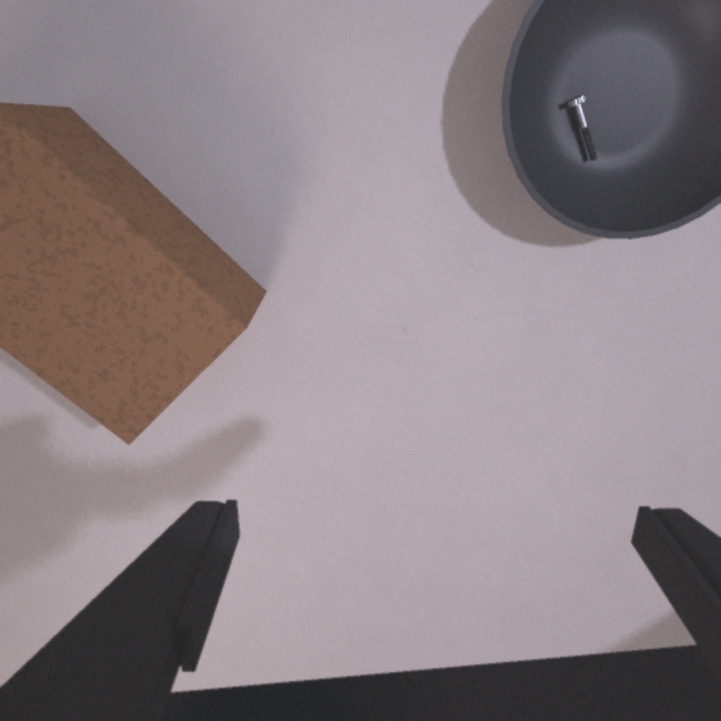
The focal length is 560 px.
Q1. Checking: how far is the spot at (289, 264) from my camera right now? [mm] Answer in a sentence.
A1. The depth of the spot at (289, 264) is 263 mm.

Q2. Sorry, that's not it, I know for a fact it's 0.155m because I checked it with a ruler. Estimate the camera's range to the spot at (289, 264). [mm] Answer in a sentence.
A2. Measured from the camera, the spot at (289, 264) is 155 mm away.

